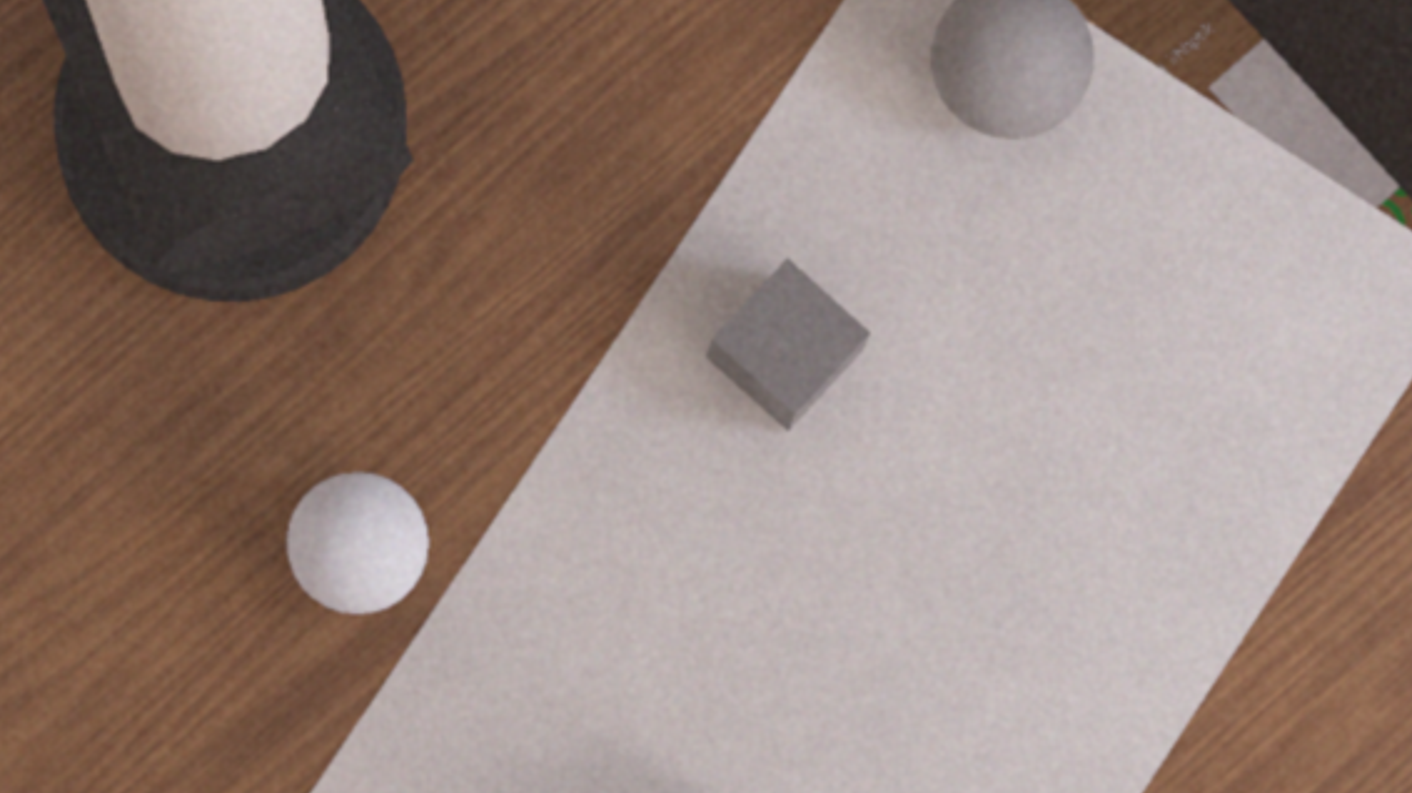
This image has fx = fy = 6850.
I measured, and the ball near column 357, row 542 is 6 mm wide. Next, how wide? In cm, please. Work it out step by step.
6 mm can't be right, so I'll go by the picture.
Depth ≈ 274.6 cm
Edges: (288, 543), (425, 543)
Size in the image = 425 - 288 = 137 px
Actual size = depth × size in the image / focal length = 274.6 × 137 / 6850 = 5.5 cm
